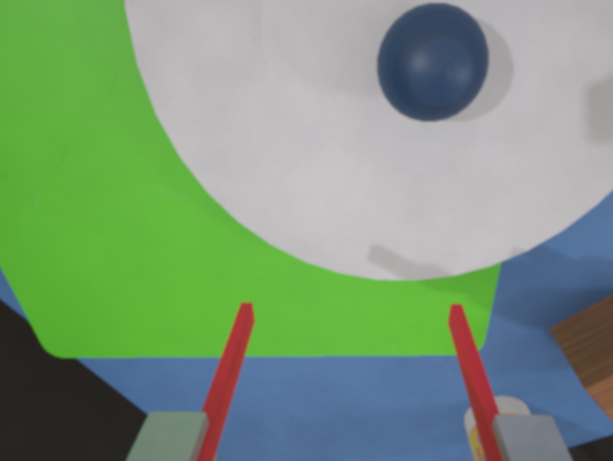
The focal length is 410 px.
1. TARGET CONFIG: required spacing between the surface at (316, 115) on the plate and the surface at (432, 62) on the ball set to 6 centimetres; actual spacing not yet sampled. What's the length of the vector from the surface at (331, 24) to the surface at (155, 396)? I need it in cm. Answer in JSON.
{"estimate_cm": 29.2}
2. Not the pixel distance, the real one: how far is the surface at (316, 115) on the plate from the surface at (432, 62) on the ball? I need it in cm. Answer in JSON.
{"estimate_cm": 7.2}
